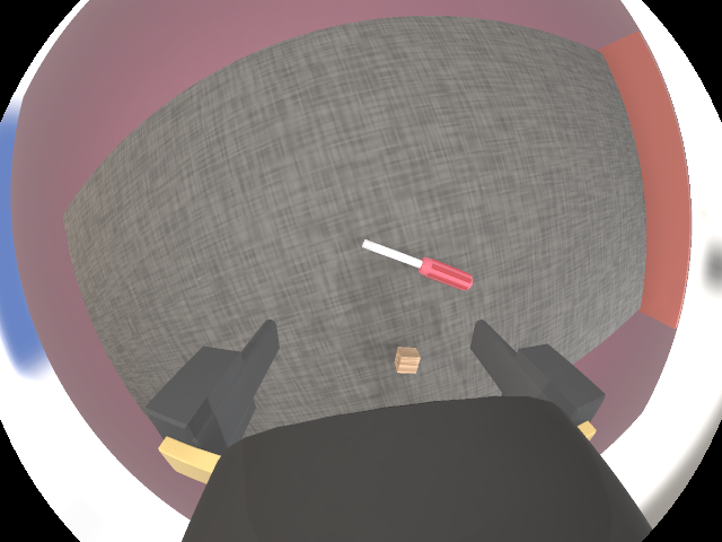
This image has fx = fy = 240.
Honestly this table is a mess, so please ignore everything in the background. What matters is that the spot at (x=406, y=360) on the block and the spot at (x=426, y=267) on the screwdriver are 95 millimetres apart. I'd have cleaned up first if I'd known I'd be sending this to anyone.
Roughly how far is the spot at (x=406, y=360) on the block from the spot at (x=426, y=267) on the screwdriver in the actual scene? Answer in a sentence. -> I get 95 millimetres.
